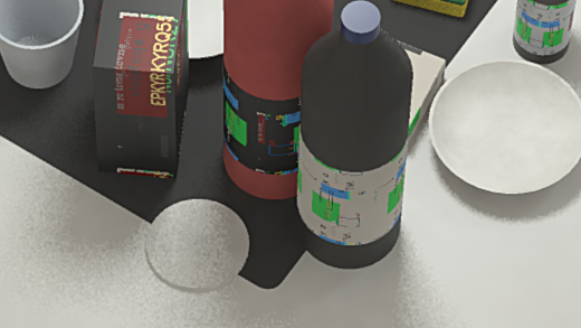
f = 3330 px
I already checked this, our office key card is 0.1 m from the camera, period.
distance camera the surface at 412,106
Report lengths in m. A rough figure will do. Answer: 2.8 m.
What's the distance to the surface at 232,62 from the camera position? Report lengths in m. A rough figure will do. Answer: 2.7 m.
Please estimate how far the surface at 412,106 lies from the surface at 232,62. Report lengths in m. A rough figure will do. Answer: 0.2 m.
